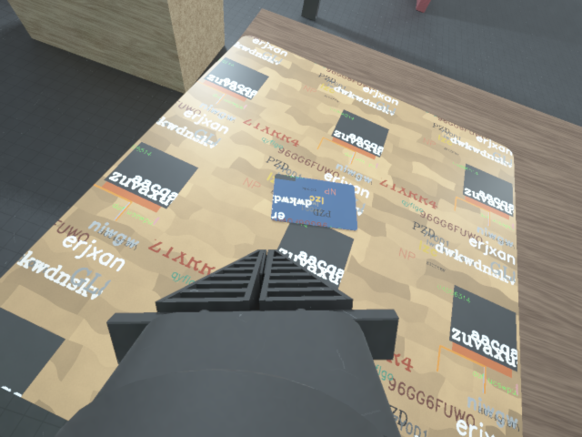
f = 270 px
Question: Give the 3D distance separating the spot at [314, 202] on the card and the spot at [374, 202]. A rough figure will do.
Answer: approx. 7 centimetres

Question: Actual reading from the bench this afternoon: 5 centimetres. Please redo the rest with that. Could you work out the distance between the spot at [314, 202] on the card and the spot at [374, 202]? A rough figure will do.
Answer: 5 centimetres

